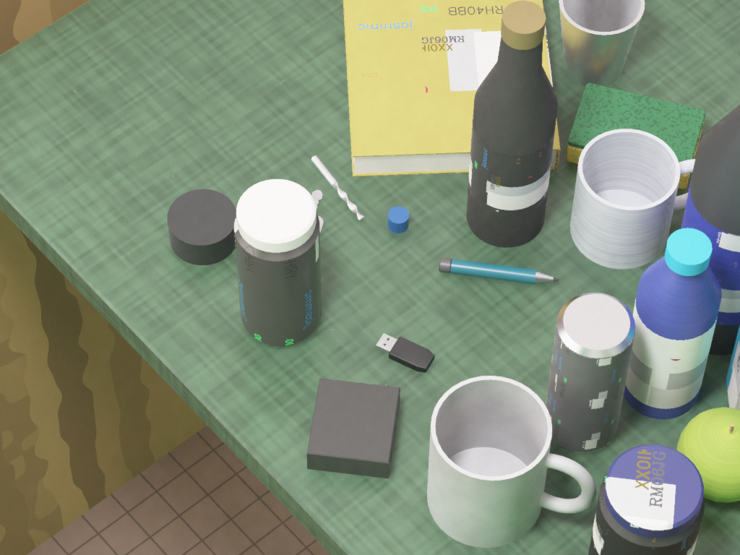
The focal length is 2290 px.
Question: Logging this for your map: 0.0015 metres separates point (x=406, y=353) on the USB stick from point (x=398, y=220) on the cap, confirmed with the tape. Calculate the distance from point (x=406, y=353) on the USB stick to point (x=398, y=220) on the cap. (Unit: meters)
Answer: About 0.1 metres, going by the photo. Is 0.0015 metres a typo?

